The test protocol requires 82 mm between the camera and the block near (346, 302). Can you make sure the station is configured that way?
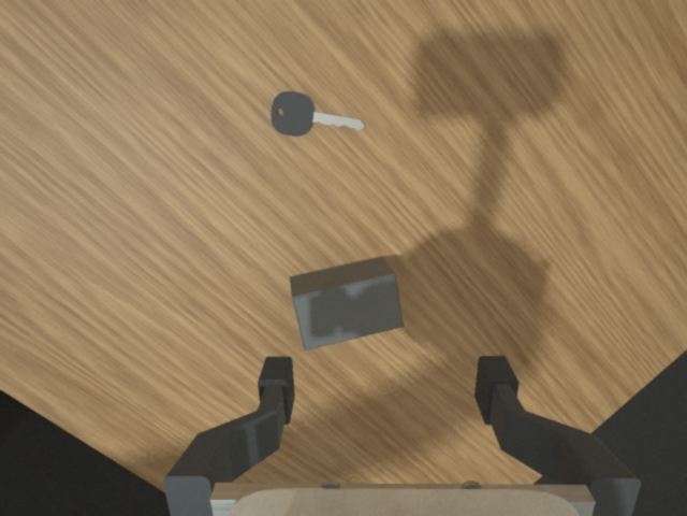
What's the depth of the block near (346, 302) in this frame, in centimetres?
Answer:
Around 24.4cm.
